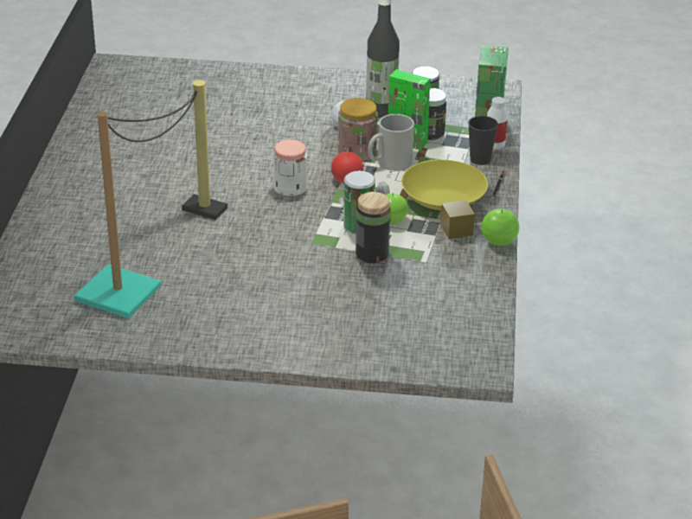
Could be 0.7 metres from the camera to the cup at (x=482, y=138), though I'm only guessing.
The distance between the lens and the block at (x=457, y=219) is 3.2 metres.
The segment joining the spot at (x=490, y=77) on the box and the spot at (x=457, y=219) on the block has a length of 0.5 metres.
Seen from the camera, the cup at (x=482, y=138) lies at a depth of 3.5 metres.
